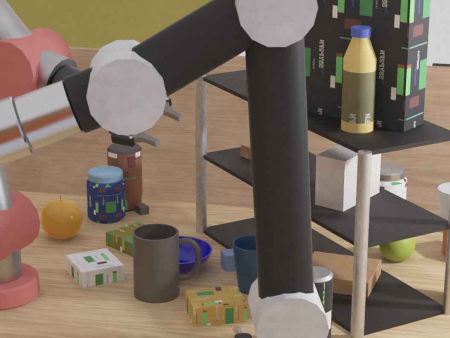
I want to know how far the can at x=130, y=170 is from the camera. The can at x=130, y=170 sits 7.6 feet from the camera.
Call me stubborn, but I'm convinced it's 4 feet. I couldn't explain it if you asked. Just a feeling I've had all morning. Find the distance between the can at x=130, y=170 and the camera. The range from the camera to the can at x=130, y=170 is 7.6 feet.
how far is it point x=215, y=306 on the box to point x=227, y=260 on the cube The 3D distance between point x=215, y=306 on the box and point x=227, y=260 on the cube comes to 0.7 feet.
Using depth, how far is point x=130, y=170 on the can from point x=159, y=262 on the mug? A straight line from point x=130, y=170 on the can to point x=159, y=262 on the mug would be 1.4 feet long.
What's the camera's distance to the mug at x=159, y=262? In camera coordinates, the mug at x=159, y=262 has a depth of 6.4 feet.
